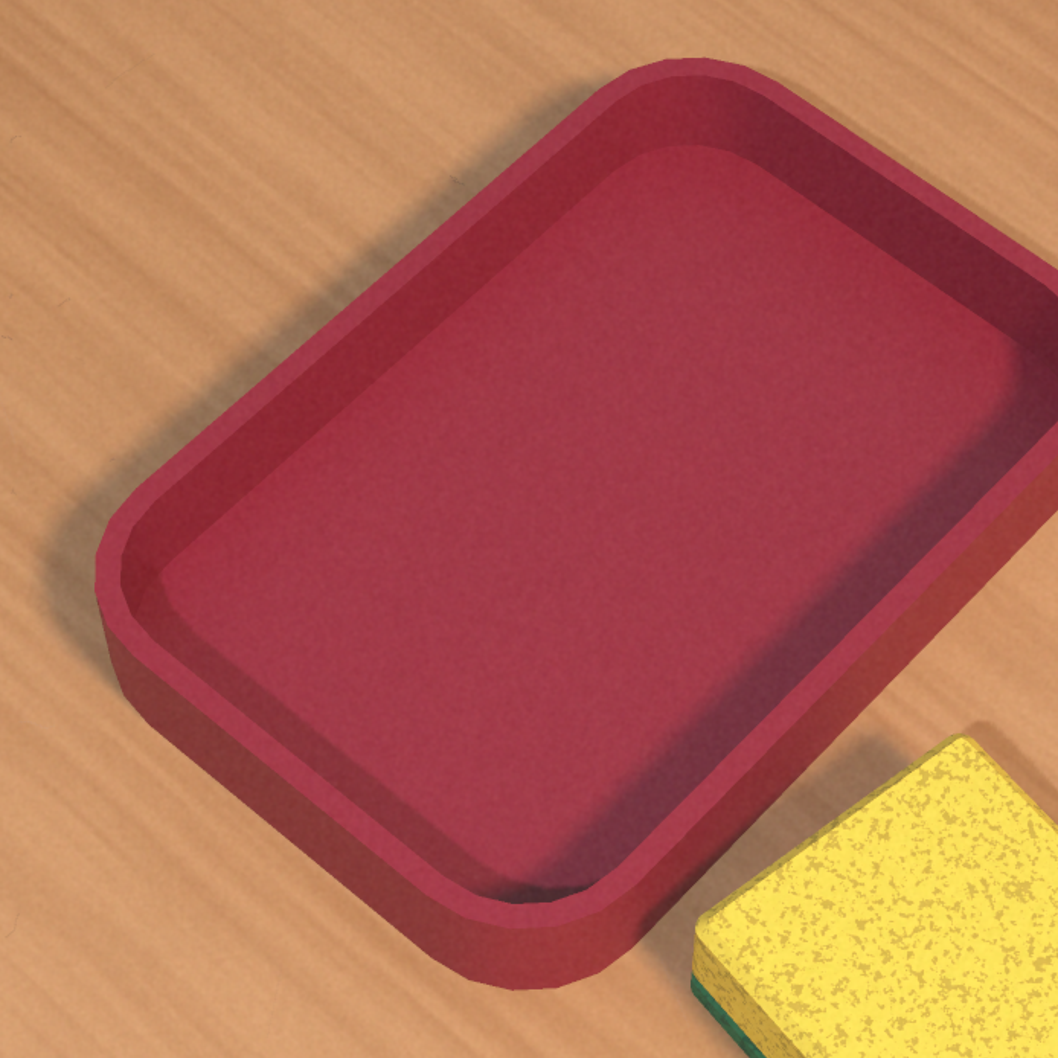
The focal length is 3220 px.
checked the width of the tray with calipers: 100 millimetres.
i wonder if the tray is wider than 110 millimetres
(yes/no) No.
